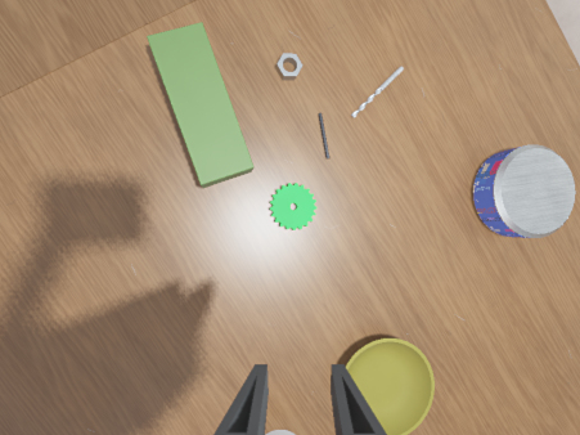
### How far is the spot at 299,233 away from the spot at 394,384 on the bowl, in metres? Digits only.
0.163

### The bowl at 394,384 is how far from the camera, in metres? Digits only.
0.327

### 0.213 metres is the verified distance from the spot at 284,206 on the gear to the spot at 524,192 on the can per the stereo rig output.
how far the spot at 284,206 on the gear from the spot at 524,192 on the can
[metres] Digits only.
0.213

